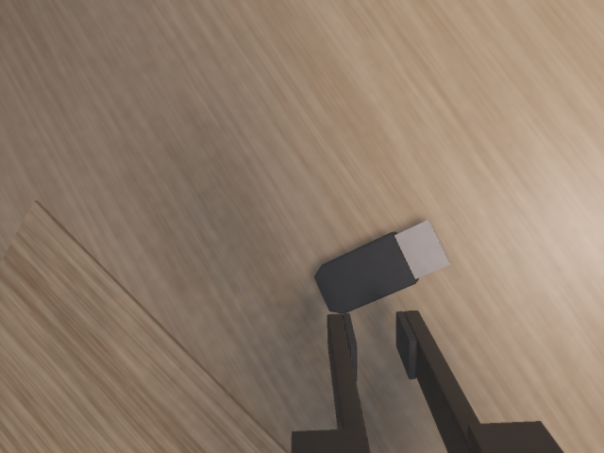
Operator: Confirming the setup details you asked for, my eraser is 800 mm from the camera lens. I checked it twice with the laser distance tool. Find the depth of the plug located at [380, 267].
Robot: 202 mm.
